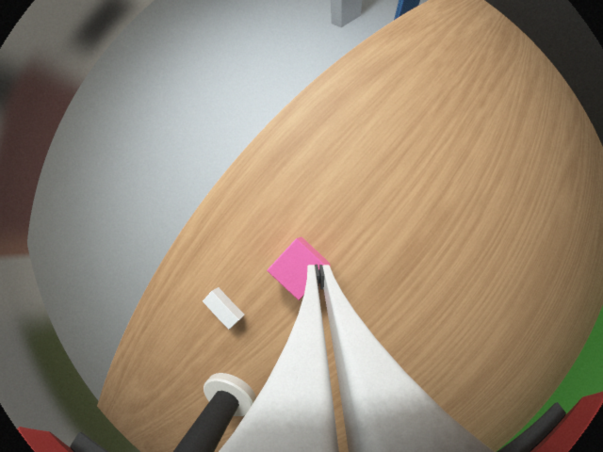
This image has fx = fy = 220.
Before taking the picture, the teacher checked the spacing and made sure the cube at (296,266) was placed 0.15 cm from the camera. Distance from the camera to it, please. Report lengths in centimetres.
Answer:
It looks closer to 21.9 cm, so I'd double-check that 0.15 cm.
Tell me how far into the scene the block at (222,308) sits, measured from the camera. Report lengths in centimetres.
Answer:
25.7 cm
